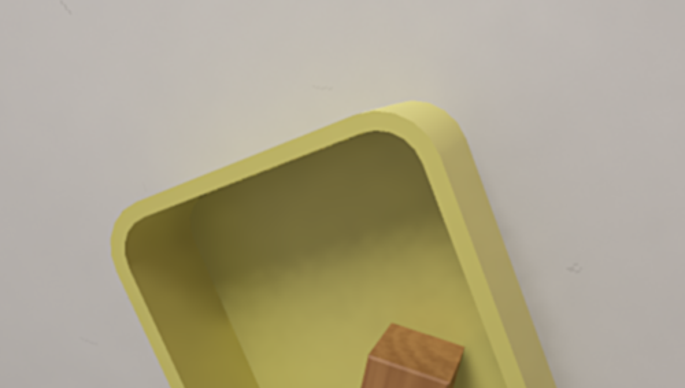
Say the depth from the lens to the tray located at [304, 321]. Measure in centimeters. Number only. 19.8
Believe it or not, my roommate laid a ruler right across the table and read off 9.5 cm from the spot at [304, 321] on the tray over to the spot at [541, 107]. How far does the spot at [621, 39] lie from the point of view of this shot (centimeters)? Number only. 15.2
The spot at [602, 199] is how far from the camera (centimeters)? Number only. 16.1
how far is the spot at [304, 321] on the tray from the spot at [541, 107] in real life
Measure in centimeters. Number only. 9.5
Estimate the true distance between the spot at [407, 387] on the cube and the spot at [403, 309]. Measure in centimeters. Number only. 2.7
